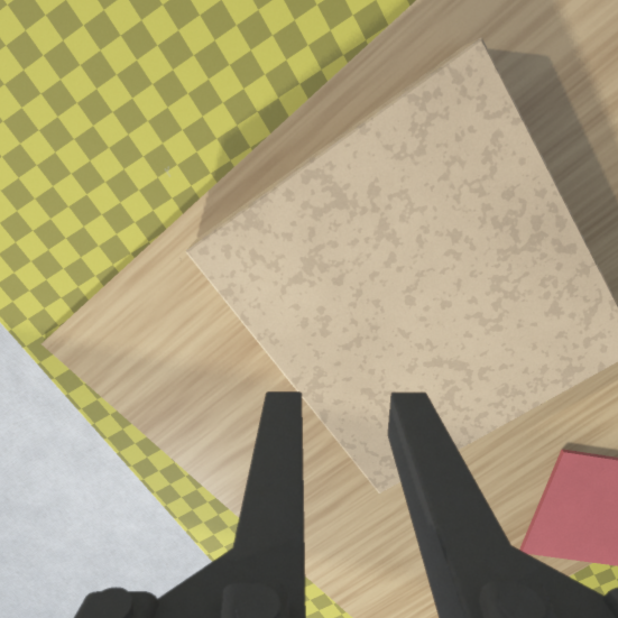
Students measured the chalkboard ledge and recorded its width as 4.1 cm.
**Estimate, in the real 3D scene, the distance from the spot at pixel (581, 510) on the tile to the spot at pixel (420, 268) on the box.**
around 16 cm

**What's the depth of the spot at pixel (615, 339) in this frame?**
around 19.9 cm

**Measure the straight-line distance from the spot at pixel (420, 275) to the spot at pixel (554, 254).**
around 4.9 cm

